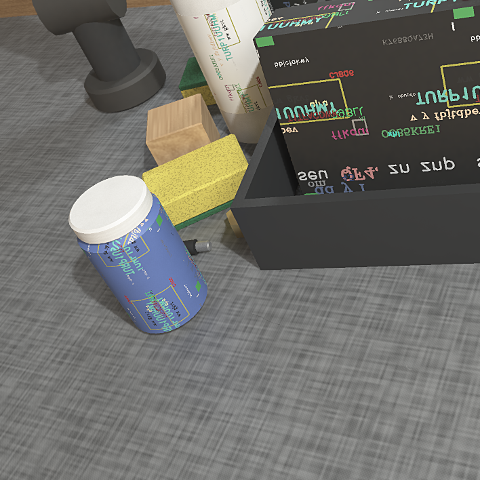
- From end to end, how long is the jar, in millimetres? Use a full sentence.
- The span of the jar along its longest direction is 132mm.
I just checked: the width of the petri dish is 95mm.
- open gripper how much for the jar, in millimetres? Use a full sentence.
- Width-wise, the jar comes in at 66mm.
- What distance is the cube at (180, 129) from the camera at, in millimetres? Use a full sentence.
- The distance between the lens and the cube at (180, 129) is 728mm.
